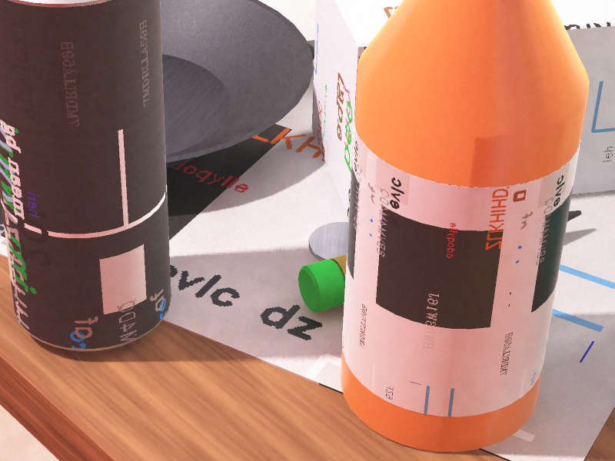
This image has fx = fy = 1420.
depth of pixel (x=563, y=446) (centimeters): 44
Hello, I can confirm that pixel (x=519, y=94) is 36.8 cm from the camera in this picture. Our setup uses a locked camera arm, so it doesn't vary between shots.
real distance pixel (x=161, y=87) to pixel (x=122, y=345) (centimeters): 8.9
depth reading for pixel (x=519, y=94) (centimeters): 36.8
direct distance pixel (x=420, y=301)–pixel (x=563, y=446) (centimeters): 7.5
